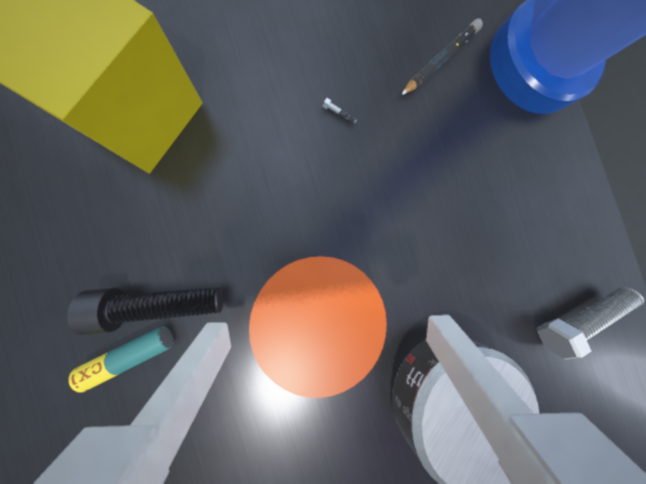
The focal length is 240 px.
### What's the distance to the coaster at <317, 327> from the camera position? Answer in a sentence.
The coaster at <317, 327> sits 163mm from the camera.

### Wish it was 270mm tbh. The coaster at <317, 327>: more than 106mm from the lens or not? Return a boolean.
true

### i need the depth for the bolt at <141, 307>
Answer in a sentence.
Relative to the camera, the bolt at <141, 307> sits at a depth of 136mm.

